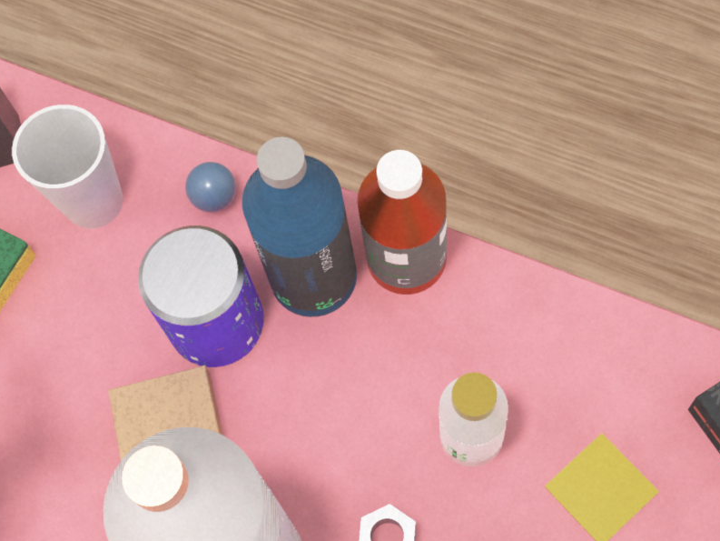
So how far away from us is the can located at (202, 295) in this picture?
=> 90 centimeters
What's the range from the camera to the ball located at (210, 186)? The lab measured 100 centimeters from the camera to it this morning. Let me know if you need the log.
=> 100 centimeters
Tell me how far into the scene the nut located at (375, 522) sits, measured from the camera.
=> 91.9 centimeters
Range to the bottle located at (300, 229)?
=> 85.2 centimeters
